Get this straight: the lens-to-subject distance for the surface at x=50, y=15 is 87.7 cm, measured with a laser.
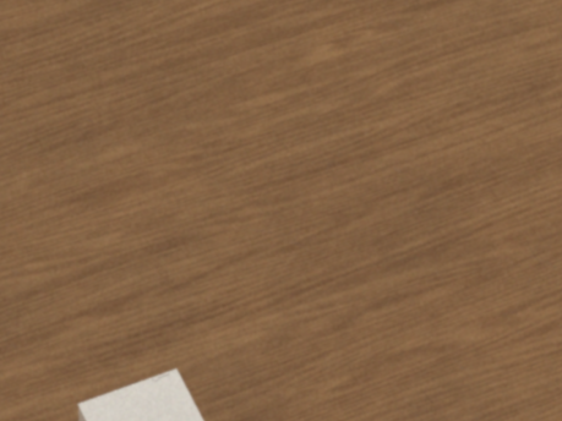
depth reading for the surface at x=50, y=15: 87.7 cm
